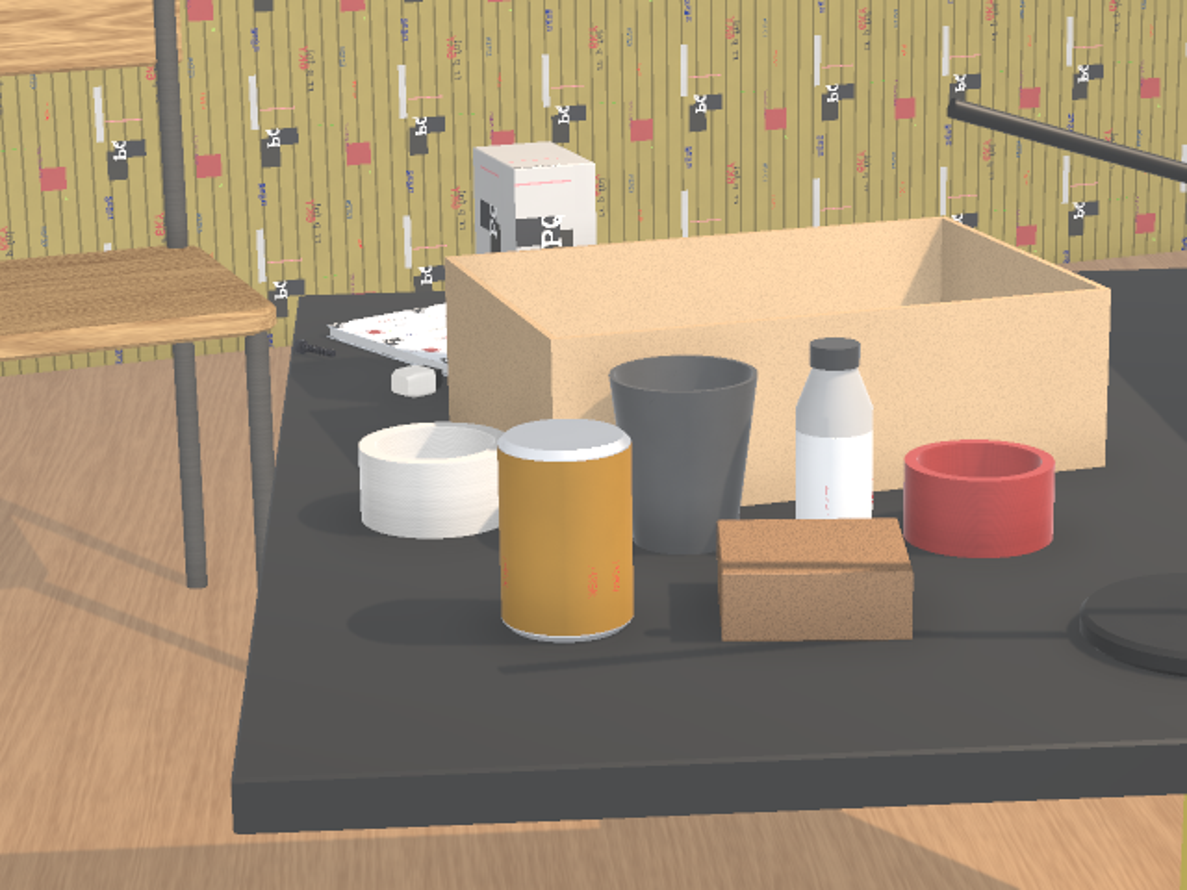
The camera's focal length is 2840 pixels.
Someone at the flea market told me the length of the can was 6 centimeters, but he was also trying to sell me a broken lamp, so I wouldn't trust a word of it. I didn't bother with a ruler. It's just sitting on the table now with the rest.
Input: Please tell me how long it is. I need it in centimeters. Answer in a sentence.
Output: The span of the can along its longest direction is 12 centimeters.
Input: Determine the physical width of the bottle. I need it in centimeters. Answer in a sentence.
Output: Edge to edge, the bottle spans 4 centimeters.
